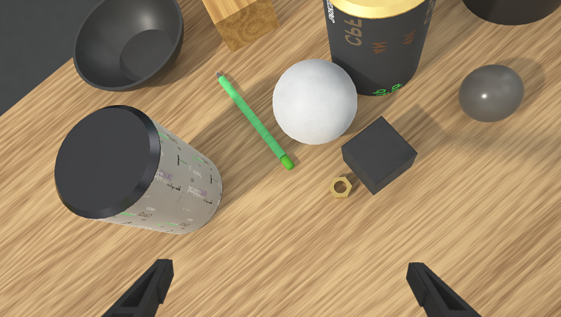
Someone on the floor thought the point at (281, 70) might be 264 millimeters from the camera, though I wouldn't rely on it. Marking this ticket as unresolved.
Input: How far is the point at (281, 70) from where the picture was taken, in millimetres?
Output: ~333 millimeters
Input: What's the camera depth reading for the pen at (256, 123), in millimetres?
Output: ~314 millimeters
